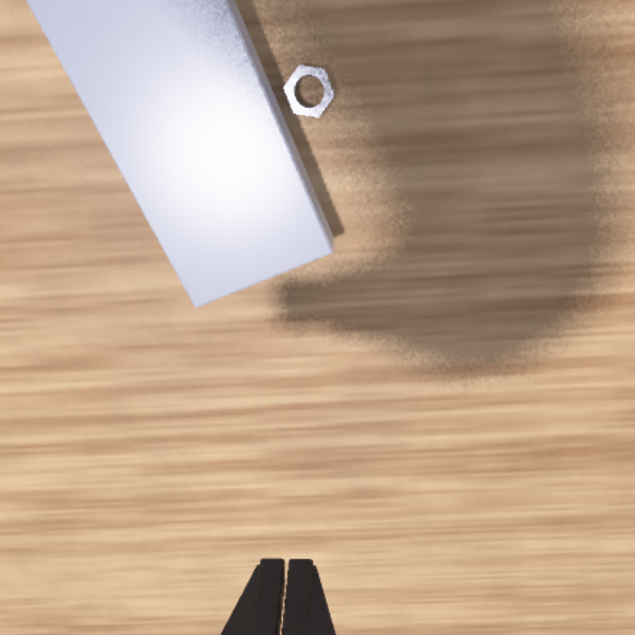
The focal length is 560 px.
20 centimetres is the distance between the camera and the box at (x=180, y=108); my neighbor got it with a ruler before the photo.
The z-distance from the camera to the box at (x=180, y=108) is 20 centimetres.
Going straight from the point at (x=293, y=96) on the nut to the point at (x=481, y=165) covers 7.8 centimetres.
